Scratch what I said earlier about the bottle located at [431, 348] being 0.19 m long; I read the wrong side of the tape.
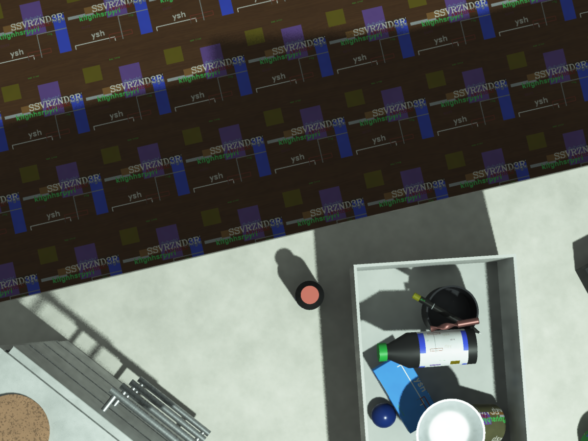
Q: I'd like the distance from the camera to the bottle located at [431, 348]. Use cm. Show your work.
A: Actual size: about 16.3 cm
Opposite edges: (376, 352), (477, 345)
Size in pixels = sqrt((477 - 376)^2 + (352 - 345)^2) = 101 px
Focal length: about 1670 px
Depth = focal length * actual size / size in pixels = 1670 * 16.3 / 101 = 269.5 cm
